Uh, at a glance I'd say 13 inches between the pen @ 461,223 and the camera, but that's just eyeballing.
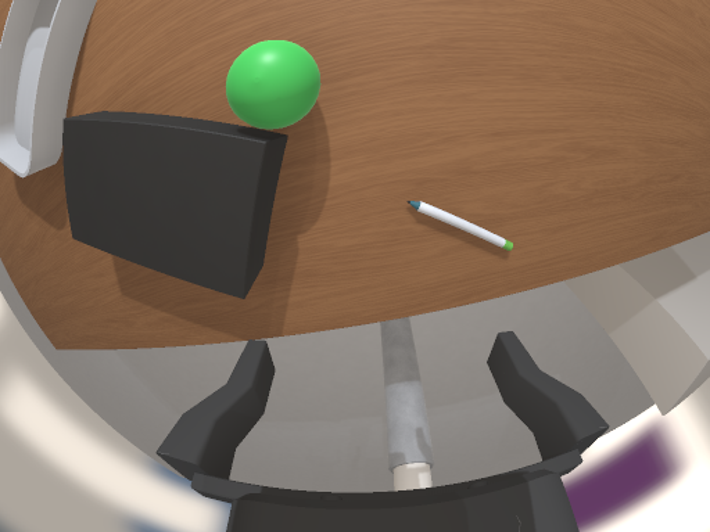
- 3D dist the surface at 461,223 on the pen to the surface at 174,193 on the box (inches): 8
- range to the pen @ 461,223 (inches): 8
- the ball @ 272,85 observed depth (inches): 4.6
